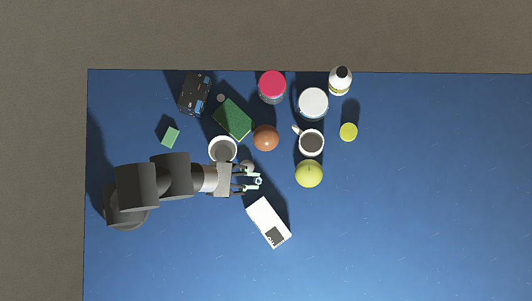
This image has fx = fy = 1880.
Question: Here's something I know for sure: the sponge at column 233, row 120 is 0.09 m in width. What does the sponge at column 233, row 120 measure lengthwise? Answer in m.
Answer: around 0.13 m

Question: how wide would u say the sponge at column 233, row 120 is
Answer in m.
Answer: 0.09 m

